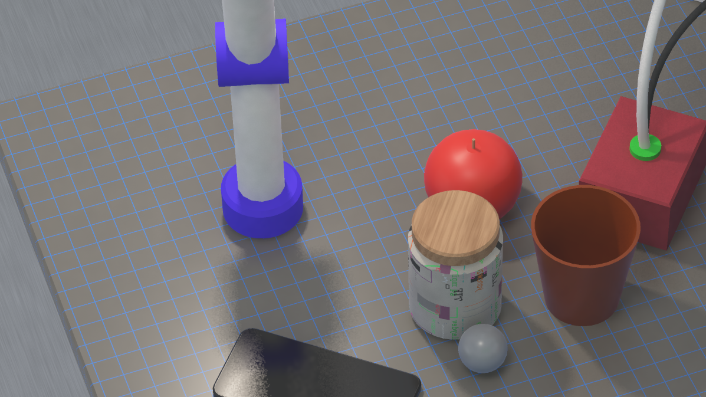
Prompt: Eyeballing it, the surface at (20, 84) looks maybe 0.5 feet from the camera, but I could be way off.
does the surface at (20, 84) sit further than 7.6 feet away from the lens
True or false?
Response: true

